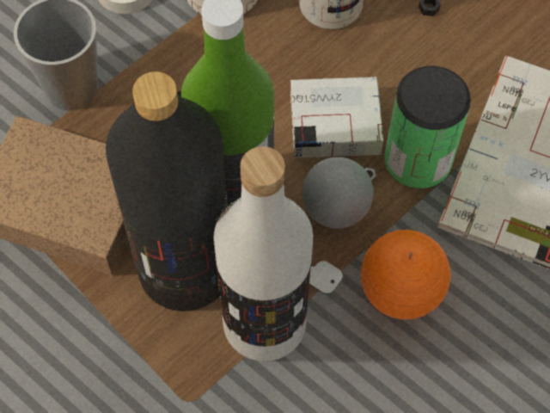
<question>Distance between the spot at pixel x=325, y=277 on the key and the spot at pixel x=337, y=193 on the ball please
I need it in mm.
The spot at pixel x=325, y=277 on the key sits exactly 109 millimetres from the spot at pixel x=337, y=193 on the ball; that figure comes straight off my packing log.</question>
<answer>109 millimetres.</answer>
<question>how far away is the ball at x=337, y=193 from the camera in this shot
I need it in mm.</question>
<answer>Approximately 1334 millimetres.</answer>
